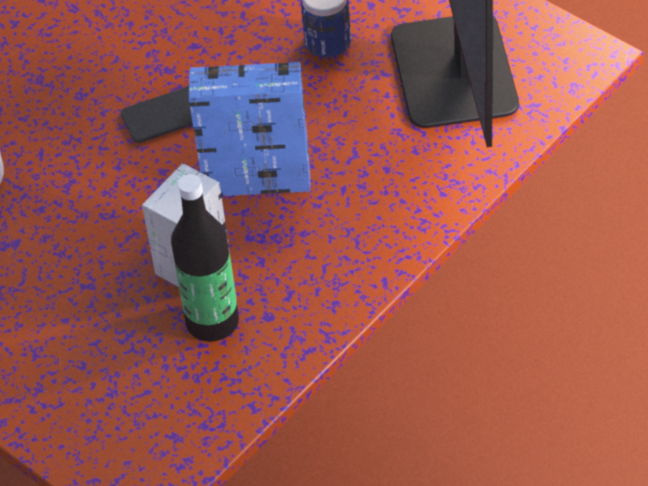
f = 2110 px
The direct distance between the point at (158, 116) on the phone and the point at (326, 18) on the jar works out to 0.3m.
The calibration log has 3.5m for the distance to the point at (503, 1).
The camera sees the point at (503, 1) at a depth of 3.5m.
